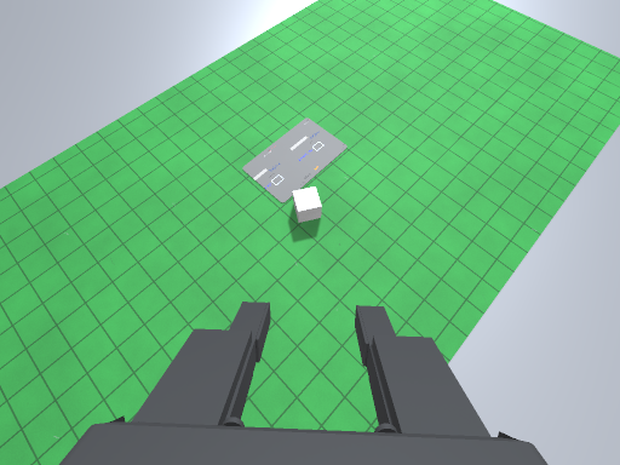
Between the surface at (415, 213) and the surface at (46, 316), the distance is 292 mm.
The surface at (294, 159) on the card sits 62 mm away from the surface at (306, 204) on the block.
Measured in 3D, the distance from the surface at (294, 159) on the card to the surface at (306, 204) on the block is 62 mm.
